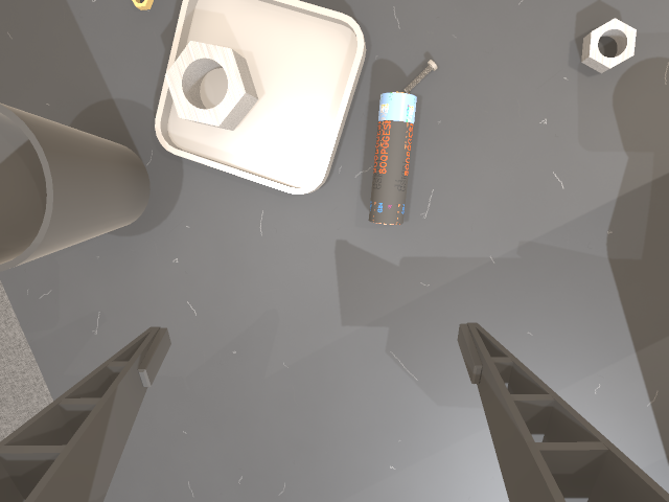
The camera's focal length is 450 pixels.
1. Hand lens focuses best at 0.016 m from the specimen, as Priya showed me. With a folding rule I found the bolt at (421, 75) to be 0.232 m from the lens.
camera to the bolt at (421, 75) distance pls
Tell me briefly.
The depth is 0.232 m.
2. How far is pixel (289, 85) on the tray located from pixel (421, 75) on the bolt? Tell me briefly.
I get 0.07 m.
